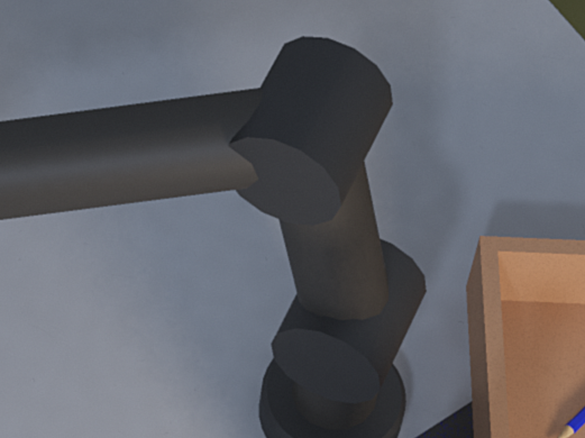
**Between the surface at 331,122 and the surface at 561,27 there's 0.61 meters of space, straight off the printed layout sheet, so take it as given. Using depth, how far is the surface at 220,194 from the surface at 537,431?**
0.33 meters

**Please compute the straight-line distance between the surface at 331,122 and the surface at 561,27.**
Straight line: 0.61 meters.

